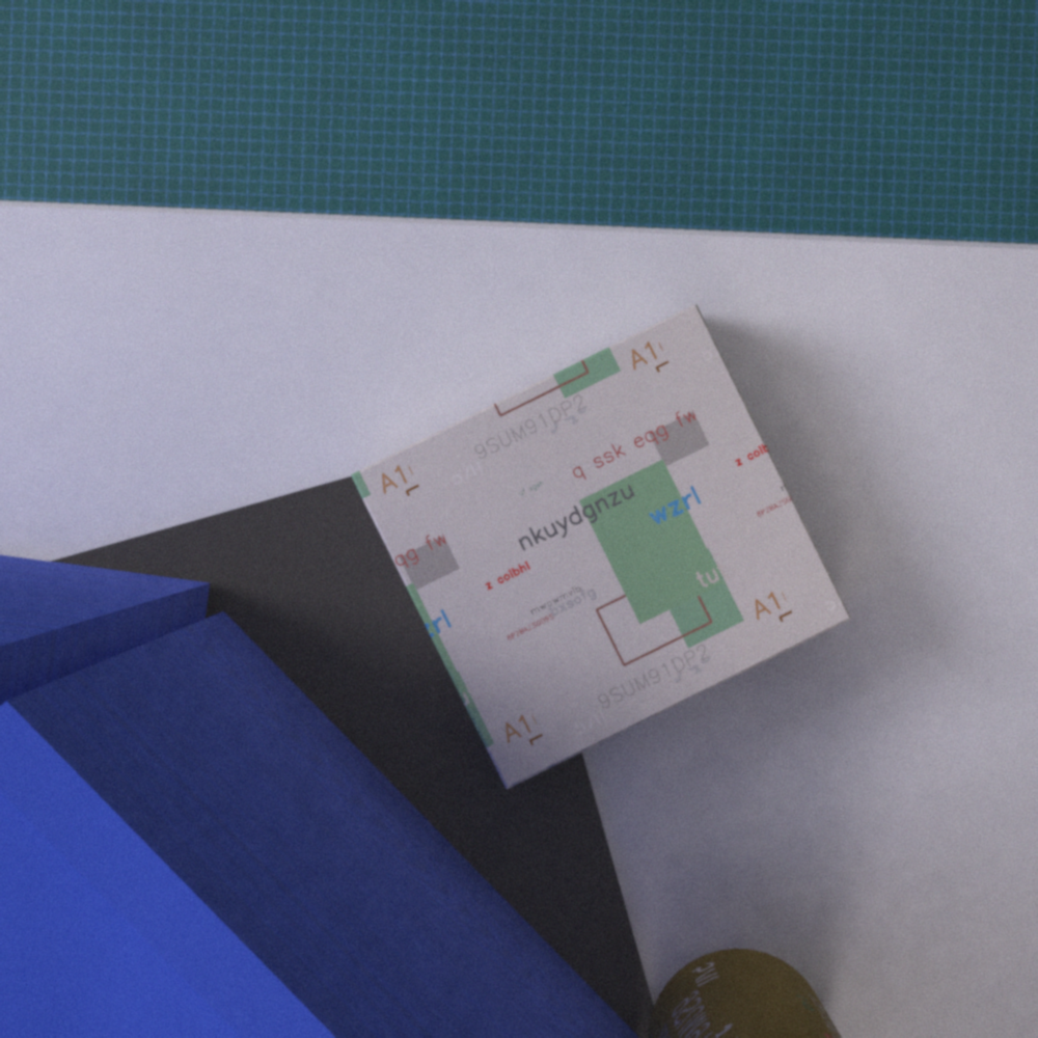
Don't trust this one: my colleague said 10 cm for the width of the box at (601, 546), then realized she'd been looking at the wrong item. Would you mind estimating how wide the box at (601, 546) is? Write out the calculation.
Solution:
Distance from the camera ~ 61.2 cm
Edge pixels: (428, 632), (773, 461)
Size in pixels = sqrt((773 - 428)**2 + (632 - 461)**2) = 385 px
Focal length ~ 1900 px
Actual size = distance from the camera * size in pixels / focal length = 61.2 * 385 / 1900 = 12.4 cm
